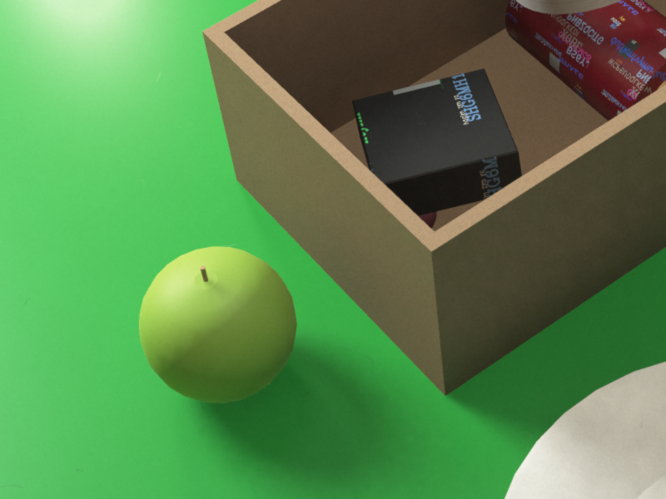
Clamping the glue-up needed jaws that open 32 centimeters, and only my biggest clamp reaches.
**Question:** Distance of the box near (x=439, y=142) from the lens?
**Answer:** 85.8 centimeters.

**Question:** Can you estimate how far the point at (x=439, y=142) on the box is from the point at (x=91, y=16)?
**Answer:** 31.2 centimeters.

